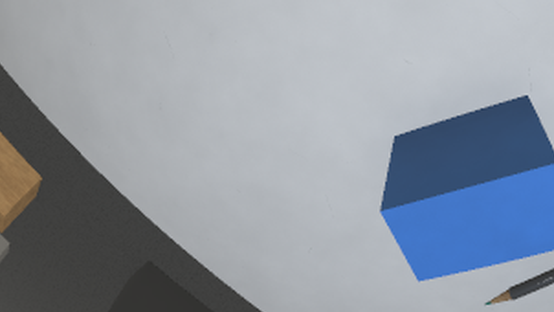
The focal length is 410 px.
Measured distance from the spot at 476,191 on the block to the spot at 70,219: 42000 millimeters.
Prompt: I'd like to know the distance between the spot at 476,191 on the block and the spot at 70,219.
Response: It looks closer to 1928 millimeters, so I'd double-check that 42000 millimeters.

